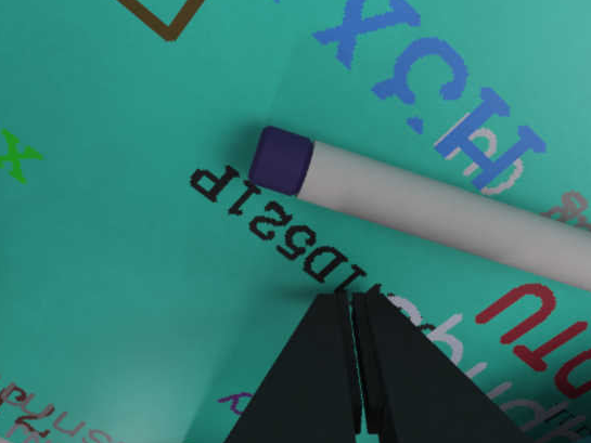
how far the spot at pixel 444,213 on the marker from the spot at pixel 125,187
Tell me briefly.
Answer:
I'd say 6.2 cm.
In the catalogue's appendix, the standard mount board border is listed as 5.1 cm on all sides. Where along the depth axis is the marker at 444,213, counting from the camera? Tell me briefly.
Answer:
The depth is 9 cm.
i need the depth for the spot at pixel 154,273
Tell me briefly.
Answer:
11.1 cm.
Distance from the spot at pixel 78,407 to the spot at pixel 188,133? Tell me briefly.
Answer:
Estimated: 8.3 cm.
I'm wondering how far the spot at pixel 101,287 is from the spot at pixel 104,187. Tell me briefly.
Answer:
About 2.5 cm.
